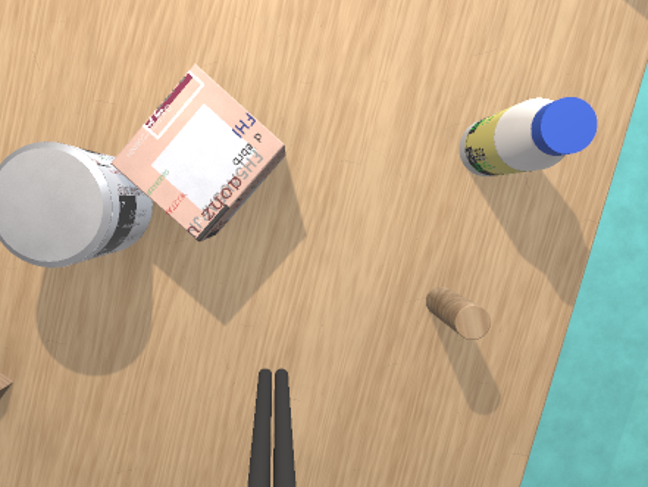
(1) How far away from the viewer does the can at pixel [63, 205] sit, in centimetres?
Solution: 32.8 centimeters.
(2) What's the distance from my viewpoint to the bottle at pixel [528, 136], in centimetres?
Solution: 34.1 centimeters.
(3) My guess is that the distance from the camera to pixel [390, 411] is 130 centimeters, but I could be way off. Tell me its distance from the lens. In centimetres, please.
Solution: 46.2 centimeters.
